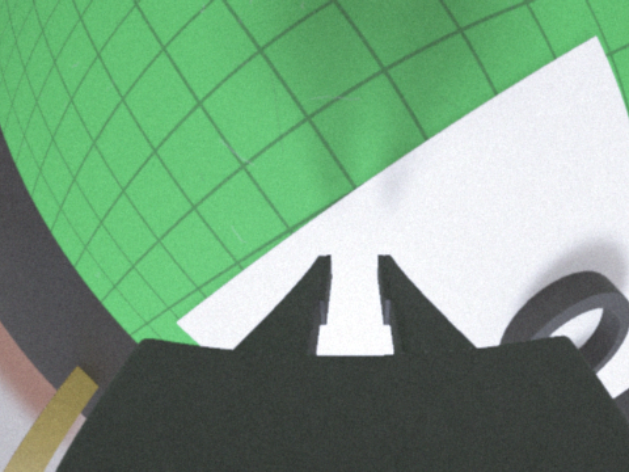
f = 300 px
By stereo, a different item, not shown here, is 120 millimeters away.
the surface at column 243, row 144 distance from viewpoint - 135 millimeters
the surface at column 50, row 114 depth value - 147 millimeters
